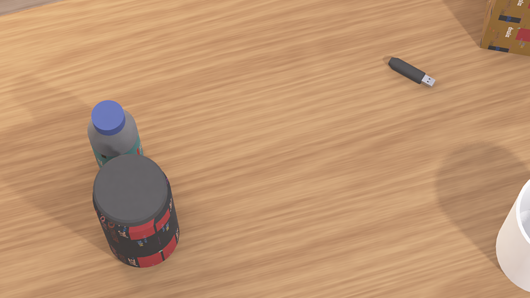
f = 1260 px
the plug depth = 127.7 cm
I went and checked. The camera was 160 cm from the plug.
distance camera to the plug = 160 cm
